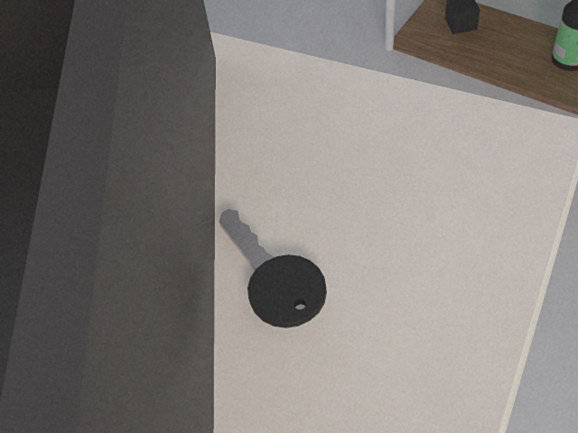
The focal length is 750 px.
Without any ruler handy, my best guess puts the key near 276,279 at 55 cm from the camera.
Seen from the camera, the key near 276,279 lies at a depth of 25.8 cm.
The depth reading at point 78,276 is 12.5 cm.
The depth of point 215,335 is 25.2 cm.
